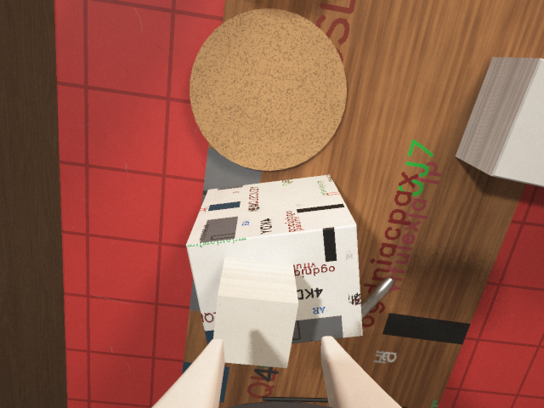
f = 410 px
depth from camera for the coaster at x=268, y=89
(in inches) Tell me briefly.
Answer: Seen from the camera, the coaster at x=268, y=89 lies at a depth of 10.2 in.
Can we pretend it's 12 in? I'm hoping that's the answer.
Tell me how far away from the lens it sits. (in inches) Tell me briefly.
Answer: The distance from the camera to the coaster at x=268, y=89 is 10.2 in.
